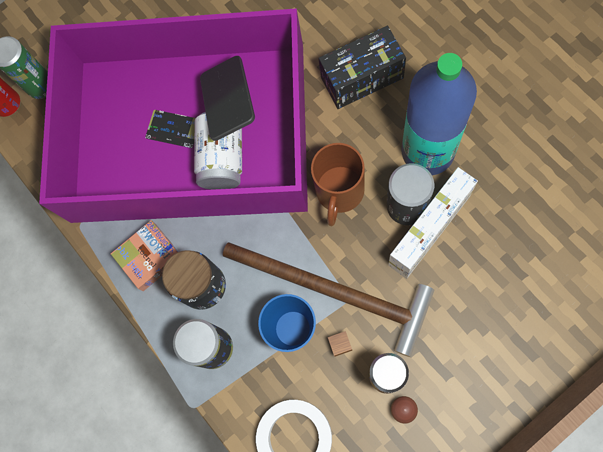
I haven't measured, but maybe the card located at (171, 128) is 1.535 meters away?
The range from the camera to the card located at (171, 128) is 1.223 meters.
